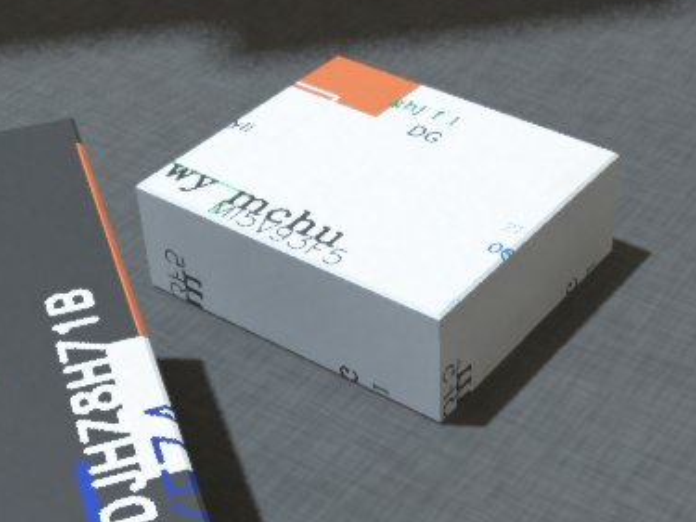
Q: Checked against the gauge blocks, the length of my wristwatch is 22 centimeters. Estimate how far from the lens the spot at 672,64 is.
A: It's 41 centimeters away.
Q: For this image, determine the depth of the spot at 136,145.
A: Somewhere near 38.6 centimeters.
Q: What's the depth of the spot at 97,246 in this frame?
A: 24.3 centimeters or so.
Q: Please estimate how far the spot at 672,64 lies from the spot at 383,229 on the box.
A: Looks like 15.2 centimeters.
